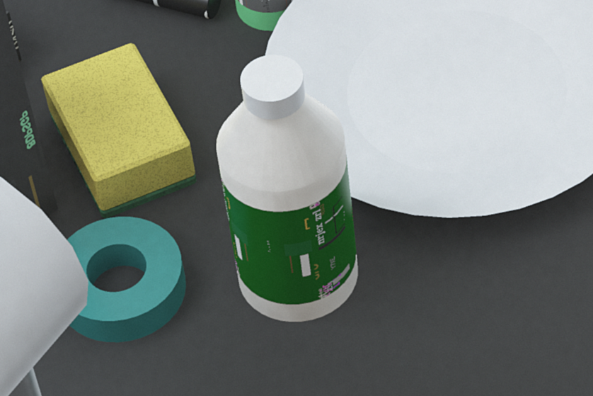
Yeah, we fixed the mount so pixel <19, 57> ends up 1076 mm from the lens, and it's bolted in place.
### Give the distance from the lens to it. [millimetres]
1076 millimeters, going by the figure you gave.

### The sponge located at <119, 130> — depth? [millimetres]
1006 millimeters from the camera.

